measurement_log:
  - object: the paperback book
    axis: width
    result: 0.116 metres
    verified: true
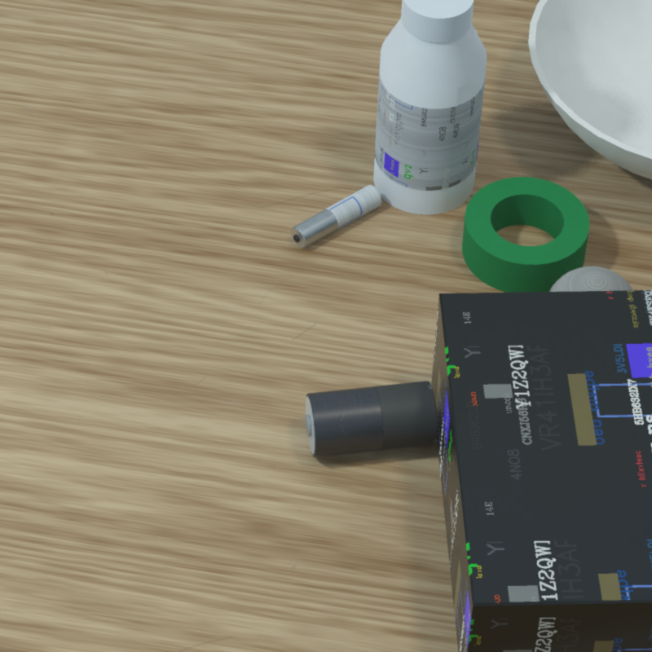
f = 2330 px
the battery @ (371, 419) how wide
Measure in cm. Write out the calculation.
Distance ≈ 93.1 cm
Edge pixels: (368, 387), (374, 450)
Span in the image = √((374 - 368)² + (450 - 387)²) = 63 px
Physical span = distance × span in the image / focal length = 93.1 × 63 / 2330 = 2.5 cm
